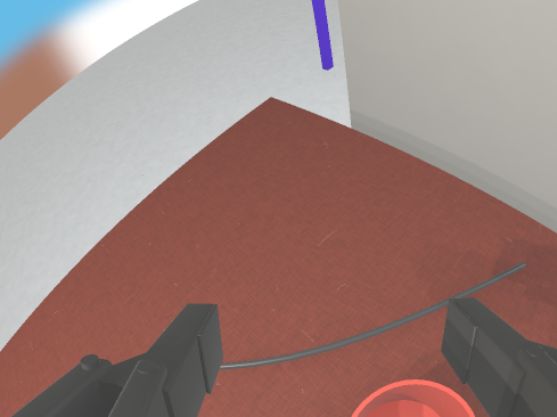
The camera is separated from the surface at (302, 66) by 93.1 inches.
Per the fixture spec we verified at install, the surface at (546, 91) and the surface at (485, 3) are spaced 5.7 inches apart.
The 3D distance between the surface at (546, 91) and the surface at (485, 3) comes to 5.7 inches.
